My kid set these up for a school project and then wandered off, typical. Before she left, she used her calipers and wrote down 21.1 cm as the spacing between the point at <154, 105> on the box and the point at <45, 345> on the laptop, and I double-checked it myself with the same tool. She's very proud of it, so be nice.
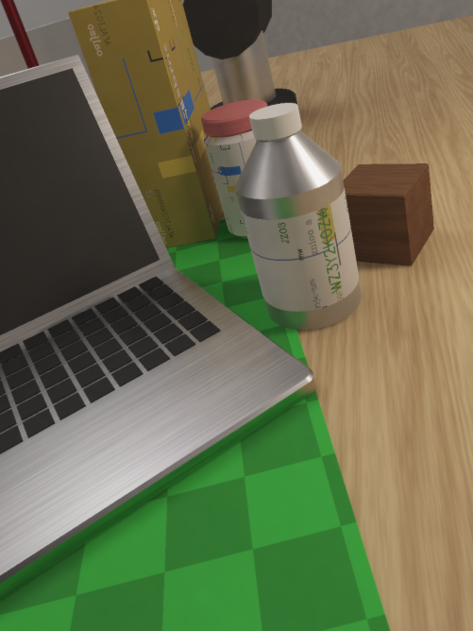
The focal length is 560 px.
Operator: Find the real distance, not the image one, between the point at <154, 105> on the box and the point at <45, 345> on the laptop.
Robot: 21.1 cm
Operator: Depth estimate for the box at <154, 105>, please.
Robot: 45.6 cm
